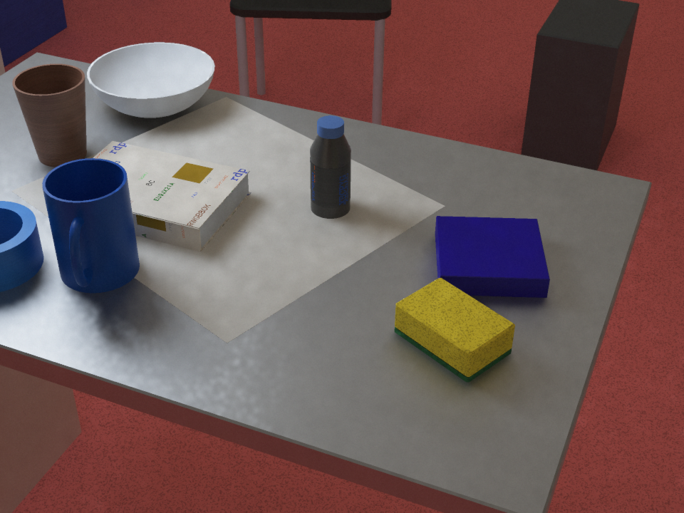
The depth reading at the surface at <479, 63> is 346 cm.
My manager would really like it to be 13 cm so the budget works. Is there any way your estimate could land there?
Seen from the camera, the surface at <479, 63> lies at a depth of 346 cm.
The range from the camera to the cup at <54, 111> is 118 cm.
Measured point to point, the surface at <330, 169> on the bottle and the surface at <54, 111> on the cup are 34 cm apart.
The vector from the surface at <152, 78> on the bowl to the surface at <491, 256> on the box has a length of 61 cm.
